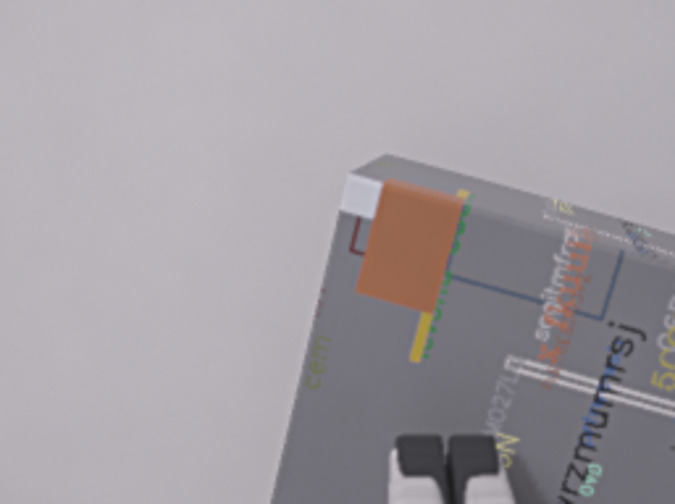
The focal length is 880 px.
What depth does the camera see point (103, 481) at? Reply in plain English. 19.8 cm, roughly.
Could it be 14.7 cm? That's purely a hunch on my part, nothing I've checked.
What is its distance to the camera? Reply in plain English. Roughly 19.8 cm from the viewpoint.
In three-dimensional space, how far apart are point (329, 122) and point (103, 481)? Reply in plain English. Just about 10 cm.
